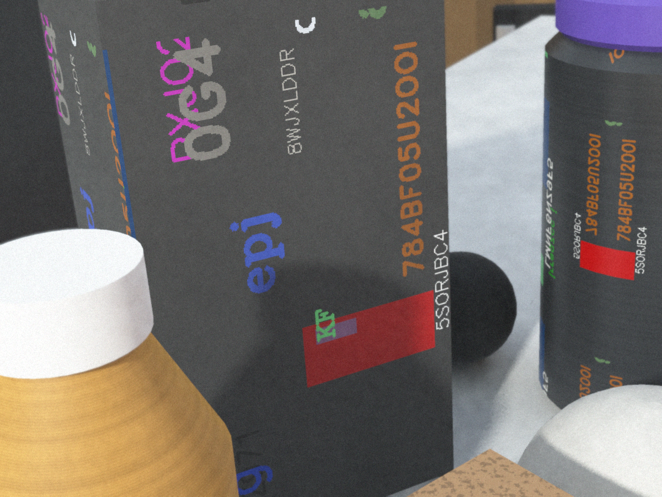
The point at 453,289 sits 360 millimetres from the camera.
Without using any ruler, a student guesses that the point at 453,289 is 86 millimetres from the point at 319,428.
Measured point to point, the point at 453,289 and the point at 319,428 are 94 millimetres apart.
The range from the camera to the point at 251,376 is 272 millimetres.
